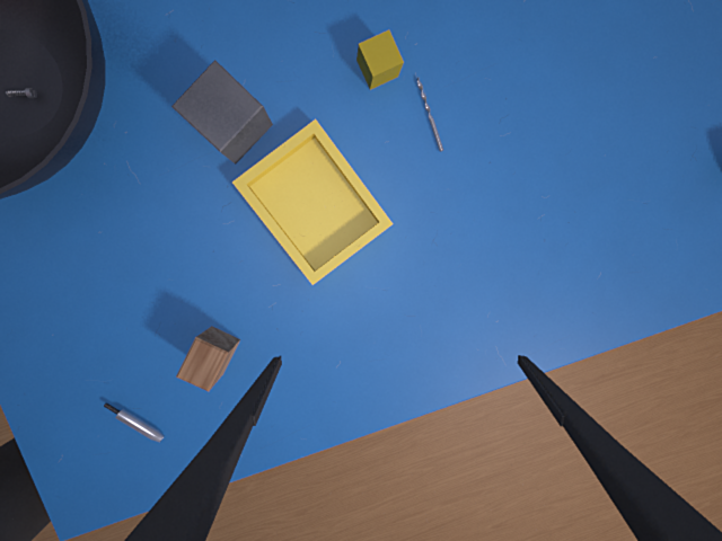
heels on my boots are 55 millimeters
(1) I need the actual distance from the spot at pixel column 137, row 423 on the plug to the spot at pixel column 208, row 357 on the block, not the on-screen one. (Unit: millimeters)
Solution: About 99 millimeters, straight-line.
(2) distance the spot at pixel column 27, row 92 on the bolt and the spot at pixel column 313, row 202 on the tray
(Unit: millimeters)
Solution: Looks like 225 millimeters.
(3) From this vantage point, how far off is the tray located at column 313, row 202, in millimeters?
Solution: It's roughly 313 millimeters from the lens.
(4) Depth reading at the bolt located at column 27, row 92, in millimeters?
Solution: Roughly 283 millimeters from the viewpoint.
